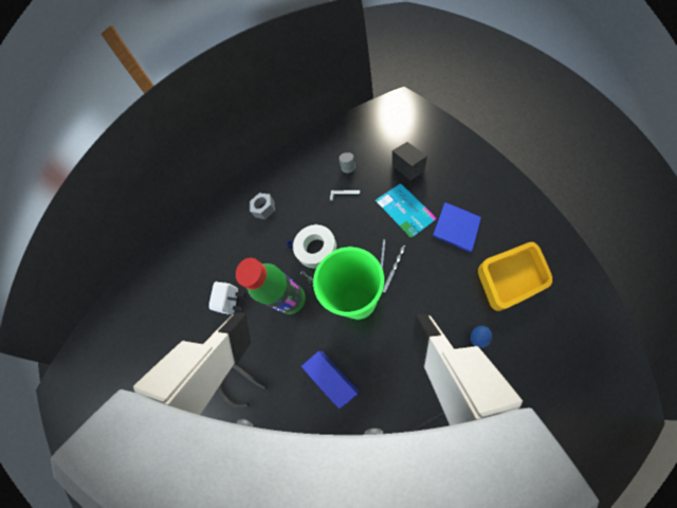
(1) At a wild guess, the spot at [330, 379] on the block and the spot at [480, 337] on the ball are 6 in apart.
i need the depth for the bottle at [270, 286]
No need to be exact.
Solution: 10 in
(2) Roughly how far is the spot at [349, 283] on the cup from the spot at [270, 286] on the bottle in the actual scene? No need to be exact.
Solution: 4 in
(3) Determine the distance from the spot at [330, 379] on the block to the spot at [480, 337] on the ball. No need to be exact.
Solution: 8 in
